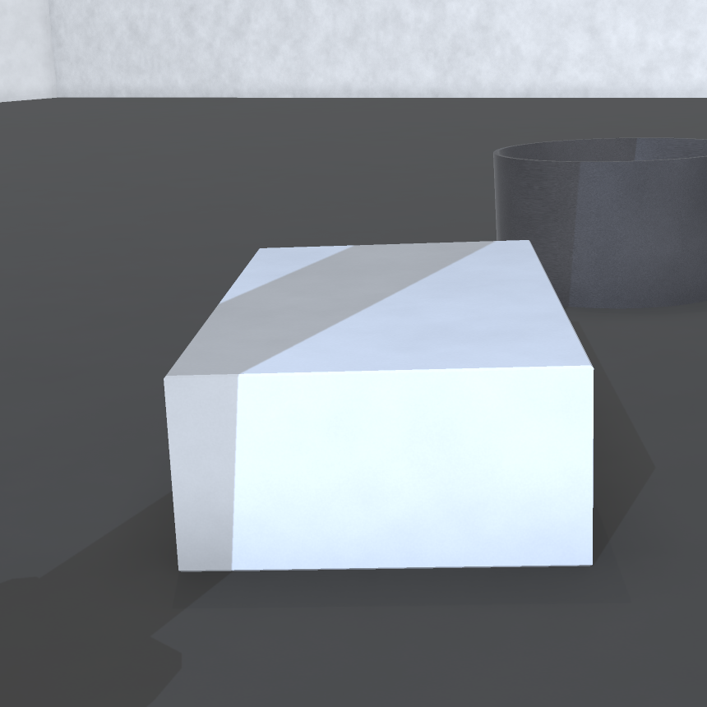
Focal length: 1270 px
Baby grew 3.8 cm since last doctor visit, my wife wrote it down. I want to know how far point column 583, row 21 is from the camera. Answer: 305.6 cm
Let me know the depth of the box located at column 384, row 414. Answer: 42.9 cm
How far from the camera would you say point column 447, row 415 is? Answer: 42.7 cm
